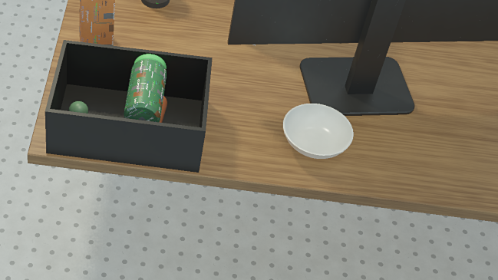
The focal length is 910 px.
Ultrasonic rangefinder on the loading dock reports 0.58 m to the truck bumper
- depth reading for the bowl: 1.84 m
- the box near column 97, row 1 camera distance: 1.86 m
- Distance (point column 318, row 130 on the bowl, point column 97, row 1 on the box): 0.52 m
